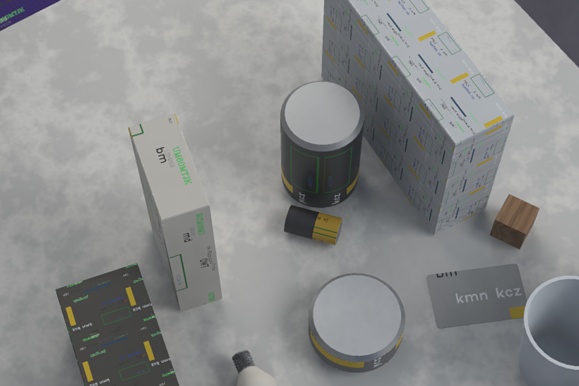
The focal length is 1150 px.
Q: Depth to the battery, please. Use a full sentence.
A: Measured from the camera, the battery is 105.4 cm away.
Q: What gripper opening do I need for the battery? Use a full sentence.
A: Edge to edge, the battery spans 2.5 cm.
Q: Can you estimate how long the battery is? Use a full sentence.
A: Along its longest axis, the battery measures 5.1 cm.
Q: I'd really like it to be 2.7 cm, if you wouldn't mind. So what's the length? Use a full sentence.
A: Along its longest axis, the battery measures 5.1 cm.
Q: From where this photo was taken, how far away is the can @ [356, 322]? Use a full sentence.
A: Seen from the camera, the can @ [356, 322] lies at a depth of 99.9 cm.
